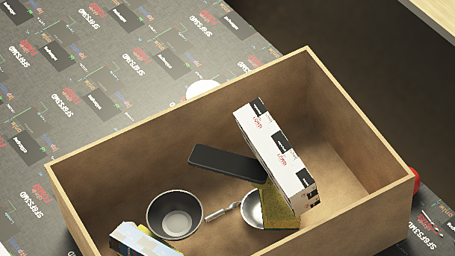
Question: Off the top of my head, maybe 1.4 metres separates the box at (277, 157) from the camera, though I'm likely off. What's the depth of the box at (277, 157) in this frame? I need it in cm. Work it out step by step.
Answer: Physical span ≈ 24.2 cm
Opposite edges: (244, 106), (310, 207)
Span in pixels = sqrt((310 - 244)^2 + (207 - 106)^2) = 121 px
Focal length ≈ 1020 px
Distance from the camera = focal length * physical span / span in pixels = 1020 * 24.2 / 121 = 204.0 cm
